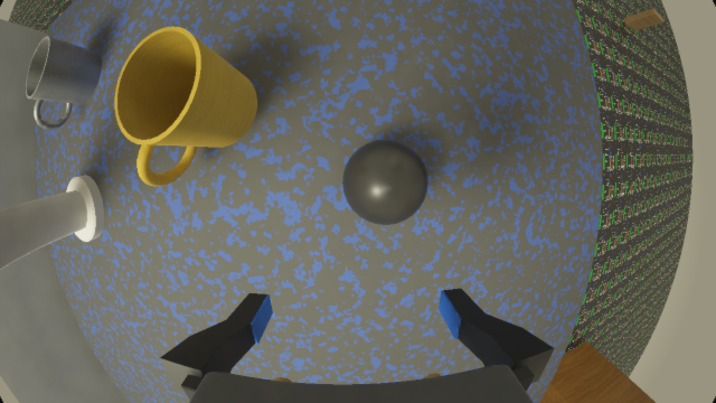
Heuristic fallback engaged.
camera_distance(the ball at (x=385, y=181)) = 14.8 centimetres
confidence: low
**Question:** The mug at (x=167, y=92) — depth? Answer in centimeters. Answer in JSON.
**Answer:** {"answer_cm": 15.8}

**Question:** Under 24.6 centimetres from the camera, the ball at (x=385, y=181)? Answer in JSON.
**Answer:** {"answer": true}

